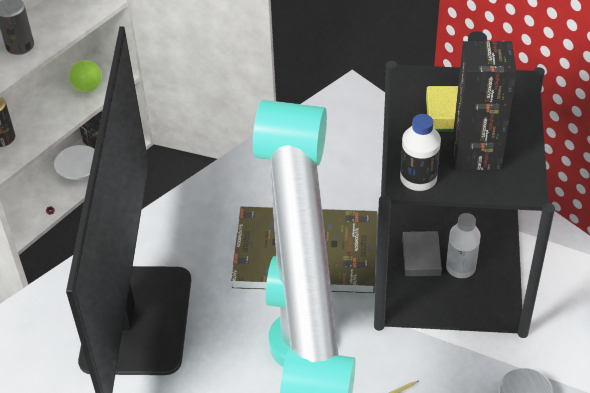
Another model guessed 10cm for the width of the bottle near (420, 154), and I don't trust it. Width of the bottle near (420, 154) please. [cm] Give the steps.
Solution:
Depth: about 172.0 cm
Opposite edges: (402, 150), (439, 153)
Apparent size = sqrt((439 - 402)^2 + (153 - 150)^2) = 37 px
Focal length: about 1180 px
True size = depth * apparent size / focal length = 172.0 * 37 / 1180 = 5.4 cm
